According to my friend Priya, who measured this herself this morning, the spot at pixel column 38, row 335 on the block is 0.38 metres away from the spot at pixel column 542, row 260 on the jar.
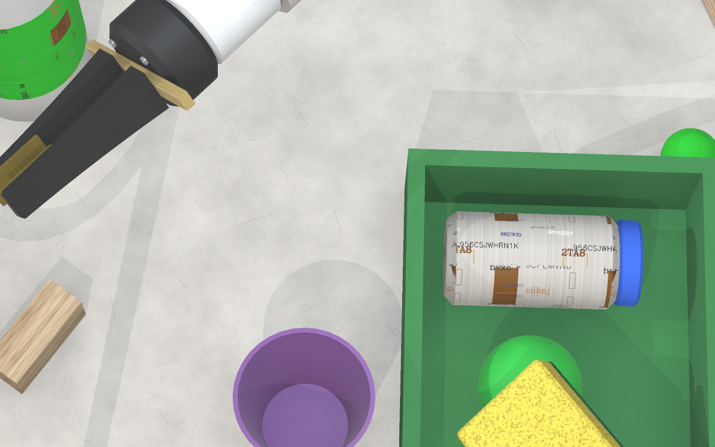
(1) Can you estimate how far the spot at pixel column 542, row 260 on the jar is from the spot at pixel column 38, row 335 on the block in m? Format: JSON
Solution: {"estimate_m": 0.38}
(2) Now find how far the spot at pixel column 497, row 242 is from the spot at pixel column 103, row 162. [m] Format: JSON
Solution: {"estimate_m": 0.32}
